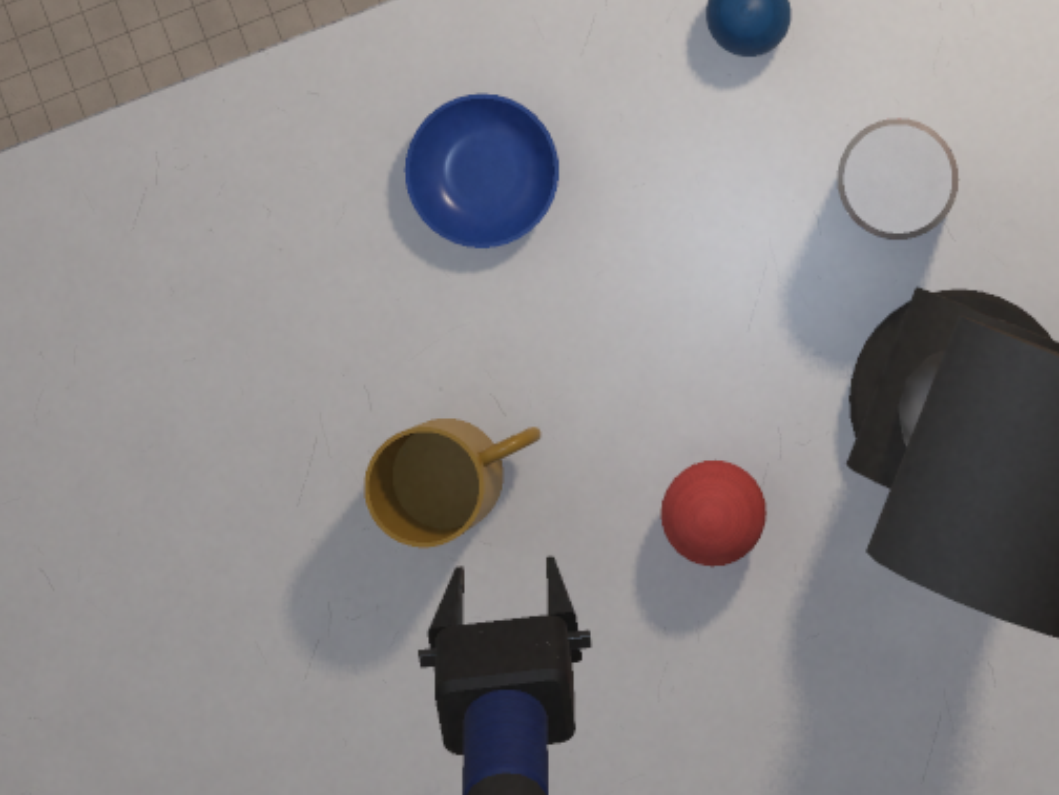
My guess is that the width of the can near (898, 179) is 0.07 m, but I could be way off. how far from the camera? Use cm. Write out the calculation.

True size ≈ 7.3 cm
Endpoints: (837, 178), (957, 178)
Size in pixels = 957 - 837 = 120 px
Focal length ≈ 2740 px
Distance from the camera = focal length · true size / size in pixels = 2740 · 7.3 / 120 = 166.7 cm
